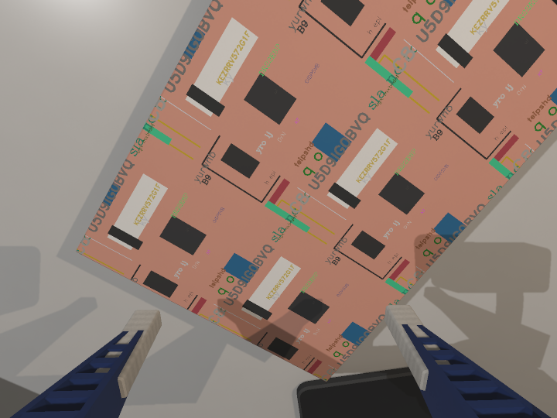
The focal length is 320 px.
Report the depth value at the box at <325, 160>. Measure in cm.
Roughly 14.4 cm

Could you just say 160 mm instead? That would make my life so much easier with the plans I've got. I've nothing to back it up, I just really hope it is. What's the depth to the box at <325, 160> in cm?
Roughly 14.4 cm

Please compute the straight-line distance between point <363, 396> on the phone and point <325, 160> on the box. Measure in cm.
Roughly 21.4 cm

